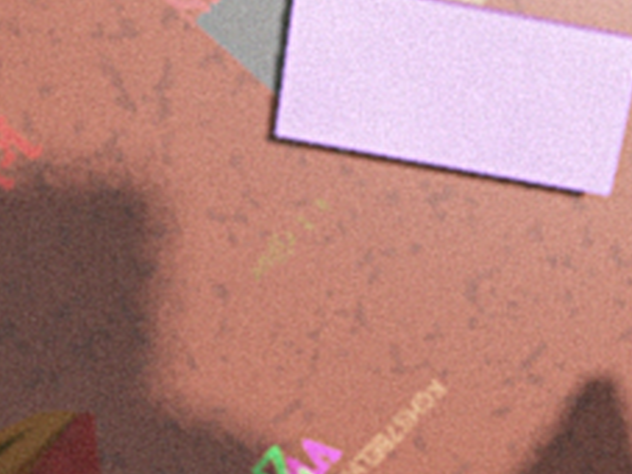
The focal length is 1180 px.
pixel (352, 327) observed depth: 10.7 in
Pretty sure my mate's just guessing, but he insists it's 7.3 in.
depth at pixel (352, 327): 10.7 in
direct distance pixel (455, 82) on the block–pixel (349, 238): 1.9 in
